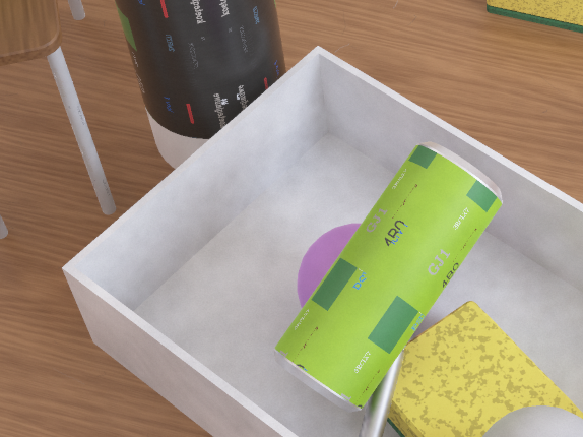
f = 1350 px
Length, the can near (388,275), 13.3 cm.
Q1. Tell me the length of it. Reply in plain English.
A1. The longest visible dimension of the can near (388,275) is 13.3 cm.

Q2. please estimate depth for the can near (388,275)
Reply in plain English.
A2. The camera sees the can near (388,275) at a depth of 65.4 cm.

